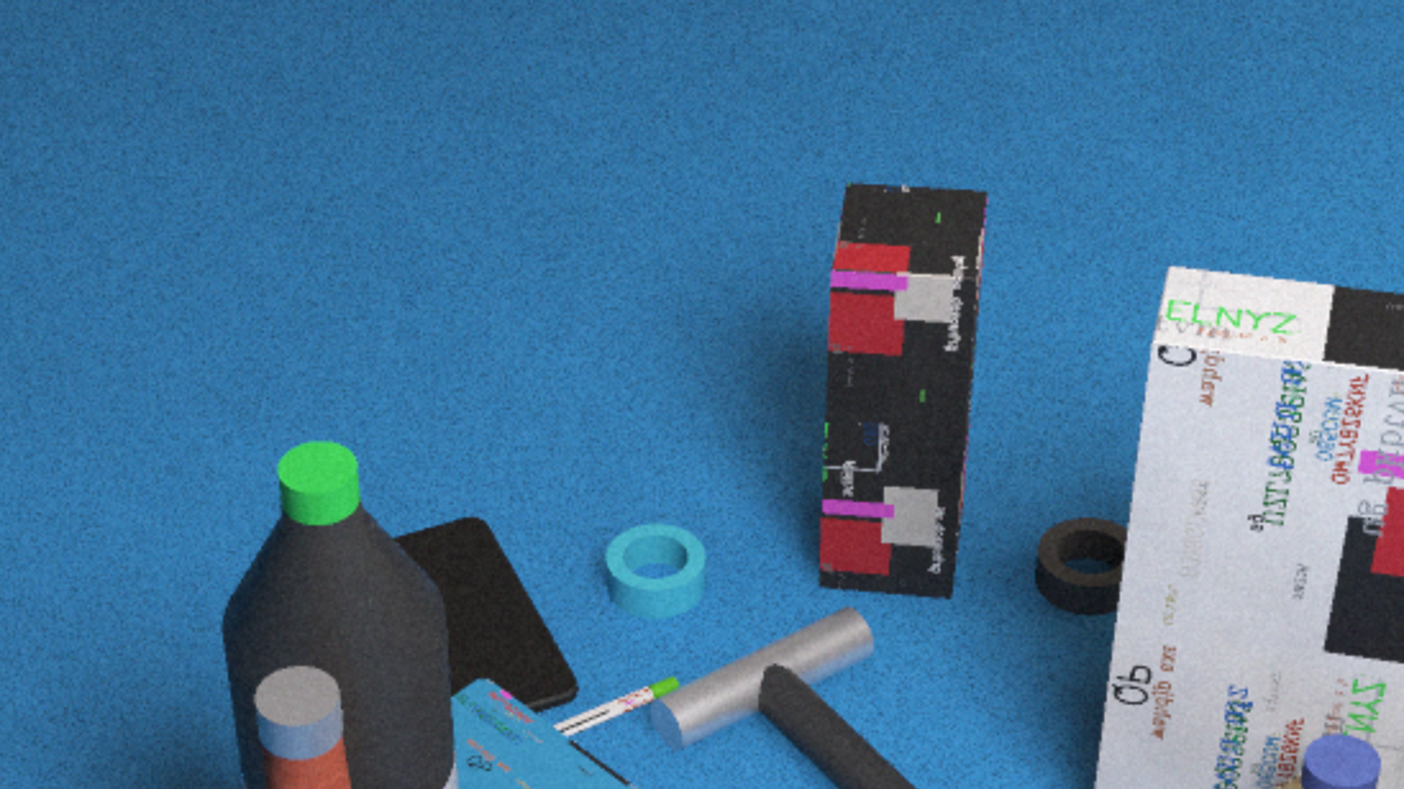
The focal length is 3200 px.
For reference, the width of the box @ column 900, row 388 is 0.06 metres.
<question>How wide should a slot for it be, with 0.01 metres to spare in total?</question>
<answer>It works out to 0.07 metres.</answer>
